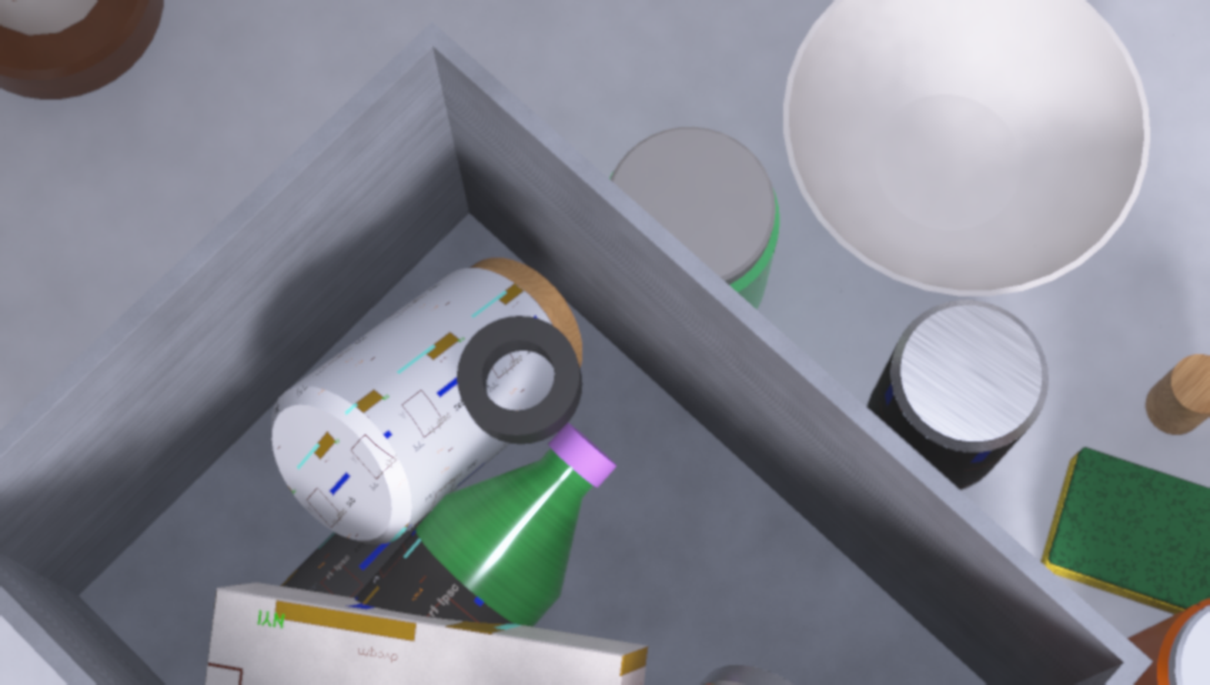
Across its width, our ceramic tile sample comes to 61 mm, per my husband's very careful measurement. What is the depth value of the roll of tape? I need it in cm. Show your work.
True size ~ 5.5 cm
Edges: (457, 379), (581, 379)
Apparent size = 581 - 457 = 124 px
Focal length ~ 1940 px
Depth = focal length * true size / apparent size = 1940 * 5.5 / 124 = 86.0 cm
